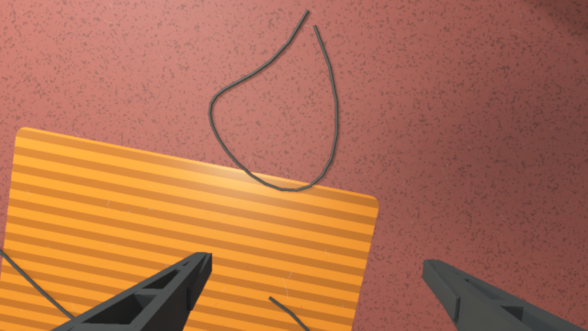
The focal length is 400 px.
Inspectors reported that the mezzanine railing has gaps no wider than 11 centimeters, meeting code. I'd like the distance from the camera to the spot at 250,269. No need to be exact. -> The spot at 250,269 has a depth from the camera of 45 centimeters.
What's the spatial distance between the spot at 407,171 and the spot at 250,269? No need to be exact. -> The straight-line distance between the spot at 407,171 and the spot at 250,269 is 21 centimeters.
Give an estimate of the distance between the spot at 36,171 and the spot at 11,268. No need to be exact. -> Taking depth into account, the spot at 36,171 and the spot at 11,268 are 12 centimeters apart.
